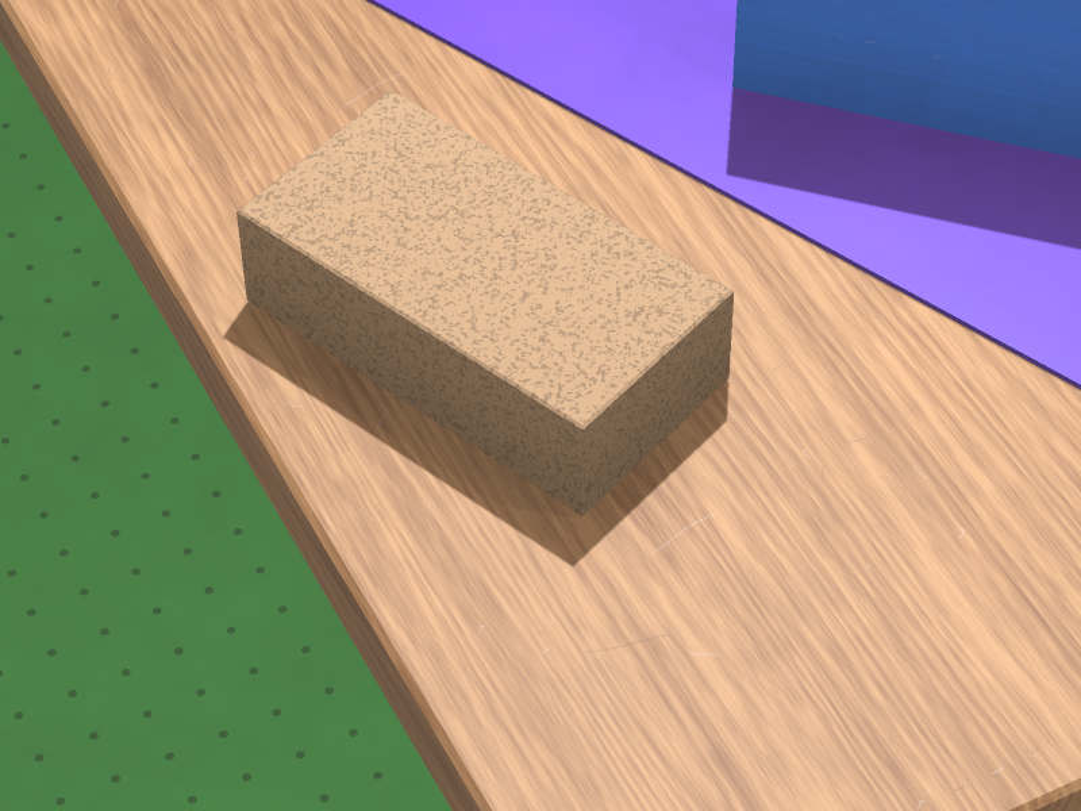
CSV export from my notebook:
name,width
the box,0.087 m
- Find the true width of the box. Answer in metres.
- 0.087 m
